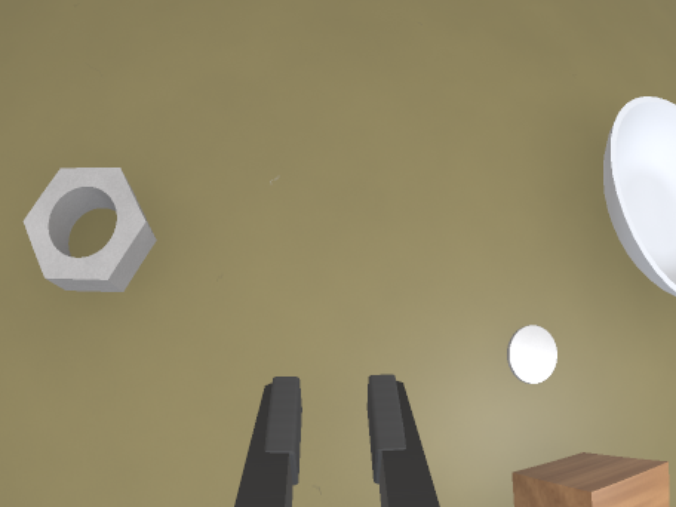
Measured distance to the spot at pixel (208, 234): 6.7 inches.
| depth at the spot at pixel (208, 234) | 6.7 inches |
